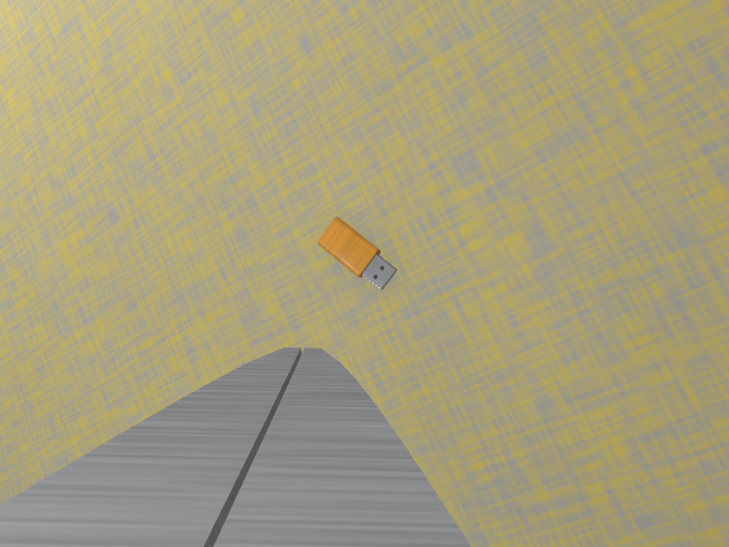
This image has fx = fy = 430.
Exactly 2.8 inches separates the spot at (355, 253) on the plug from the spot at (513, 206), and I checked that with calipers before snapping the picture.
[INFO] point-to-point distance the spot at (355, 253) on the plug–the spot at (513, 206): 2.8 inches
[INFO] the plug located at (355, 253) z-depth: 7.7 inches
